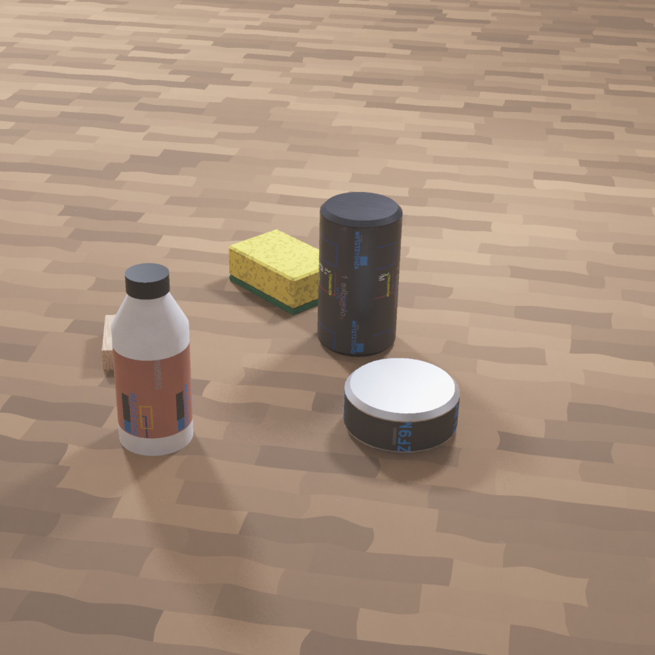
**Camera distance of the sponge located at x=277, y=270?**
Approx. 1.029 meters.

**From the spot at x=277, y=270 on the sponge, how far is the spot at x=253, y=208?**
Approx. 0.223 meters.

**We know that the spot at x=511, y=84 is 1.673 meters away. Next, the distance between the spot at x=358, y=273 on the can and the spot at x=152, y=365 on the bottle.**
Approx. 0.207 meters.

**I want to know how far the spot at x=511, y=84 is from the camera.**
1.673 meters.

